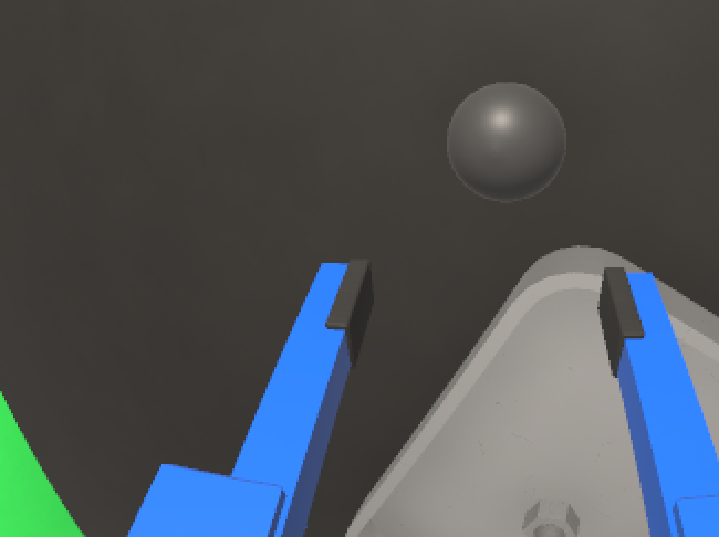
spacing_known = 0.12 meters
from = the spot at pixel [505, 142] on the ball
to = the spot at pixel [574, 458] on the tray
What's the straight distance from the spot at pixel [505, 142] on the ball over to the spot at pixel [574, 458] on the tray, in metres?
0.12 meters

